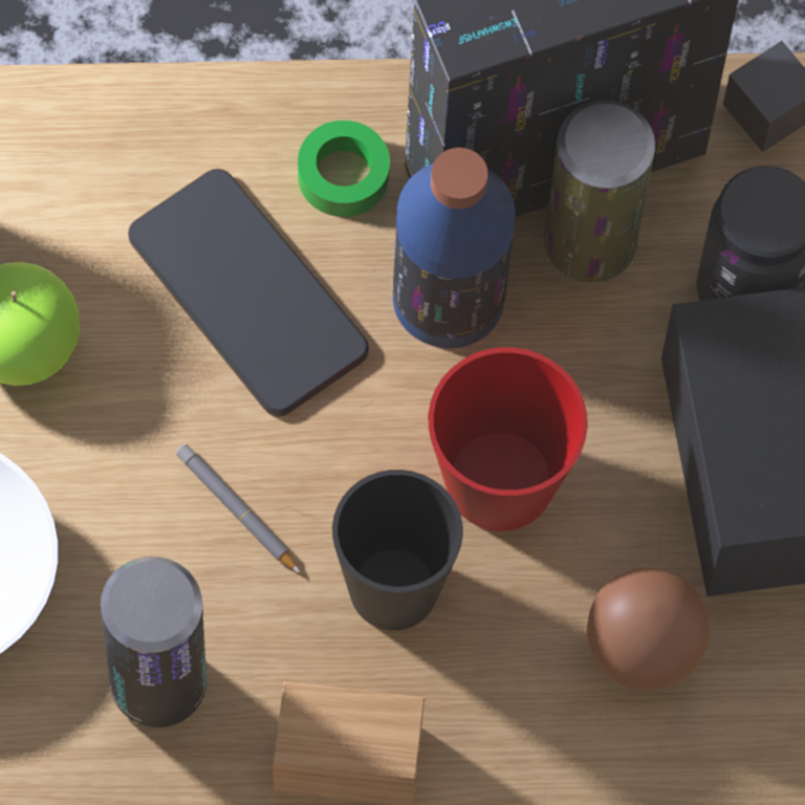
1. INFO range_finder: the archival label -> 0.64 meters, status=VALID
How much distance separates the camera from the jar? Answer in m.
2.27 meters
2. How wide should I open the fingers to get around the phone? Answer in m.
0.07 meters
